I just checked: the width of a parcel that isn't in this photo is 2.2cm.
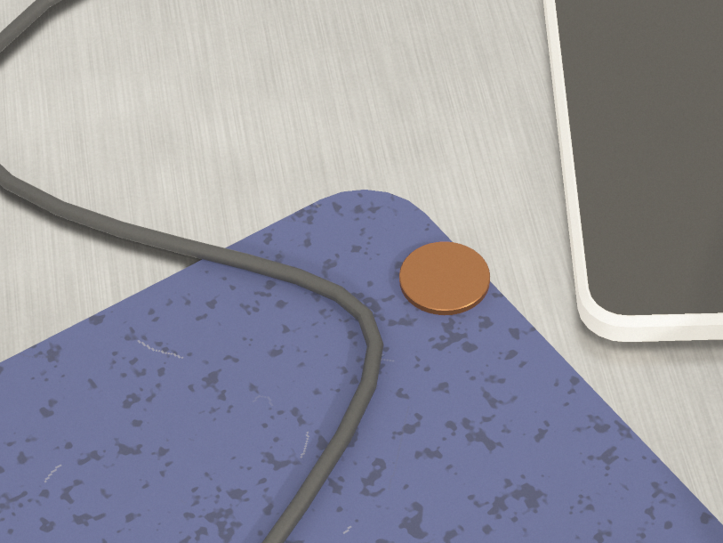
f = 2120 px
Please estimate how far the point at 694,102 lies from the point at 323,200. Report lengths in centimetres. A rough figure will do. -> 9cm.
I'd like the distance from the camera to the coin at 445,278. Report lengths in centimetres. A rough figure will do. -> 47cm.
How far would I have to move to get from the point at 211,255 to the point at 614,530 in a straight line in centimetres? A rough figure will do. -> 11cm.
